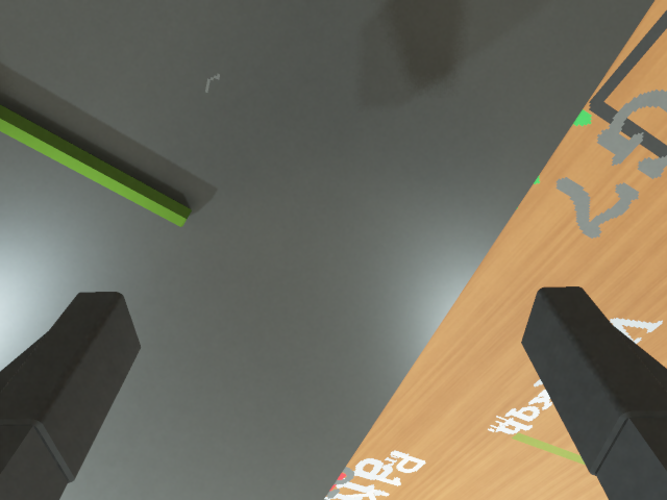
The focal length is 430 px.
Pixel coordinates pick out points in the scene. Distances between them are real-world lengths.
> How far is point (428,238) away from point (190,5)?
Roughly 7.8 centimeters
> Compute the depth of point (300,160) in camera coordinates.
Roughly 10.5 centimeters
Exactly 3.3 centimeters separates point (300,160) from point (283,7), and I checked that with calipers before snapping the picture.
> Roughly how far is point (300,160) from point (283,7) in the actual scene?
3.3 centimeters
